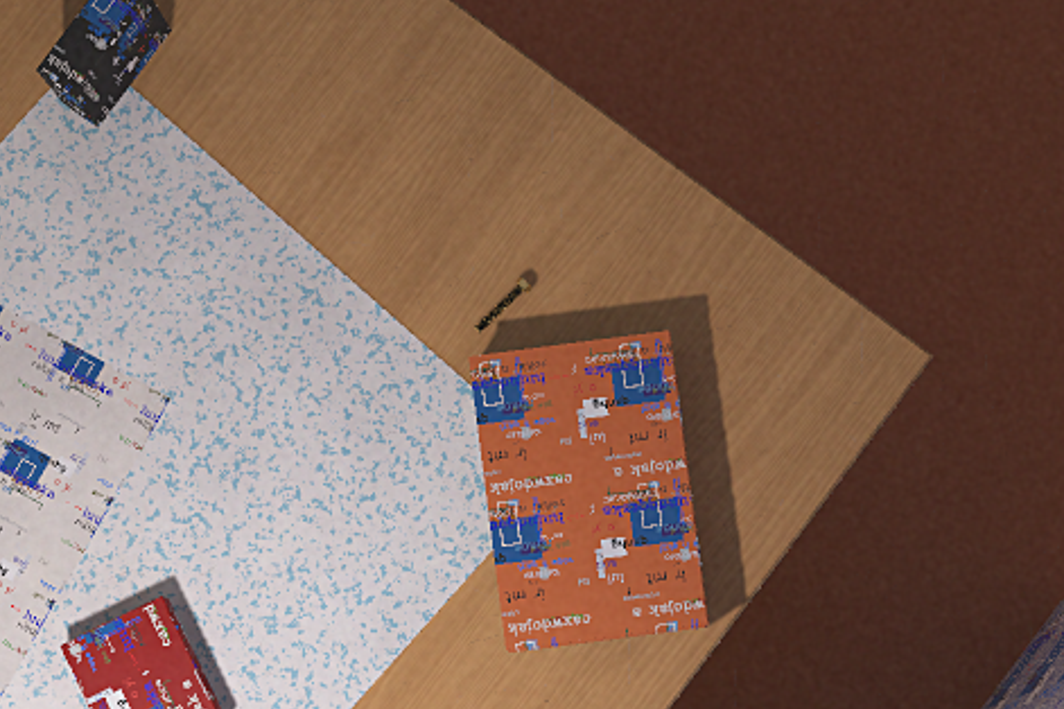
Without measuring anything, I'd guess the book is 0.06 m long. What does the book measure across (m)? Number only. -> 0.12
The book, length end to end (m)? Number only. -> 0.18
